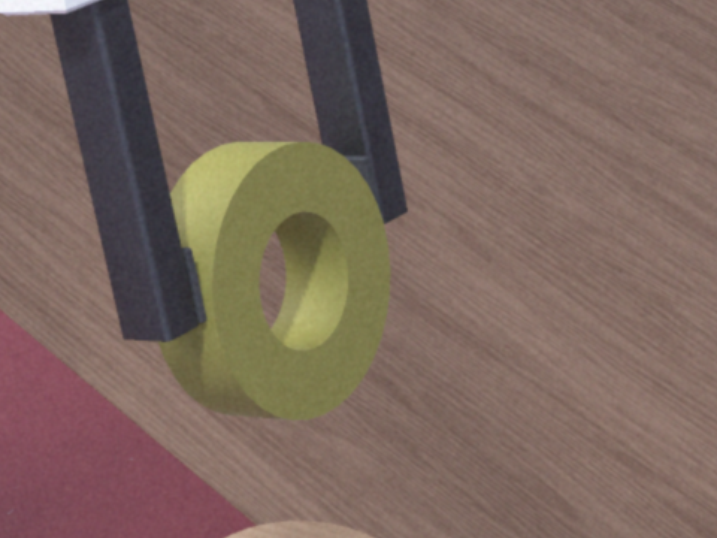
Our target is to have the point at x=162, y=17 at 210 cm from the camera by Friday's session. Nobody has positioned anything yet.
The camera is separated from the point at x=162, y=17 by 286 cm.
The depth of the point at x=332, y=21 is 69 cm.
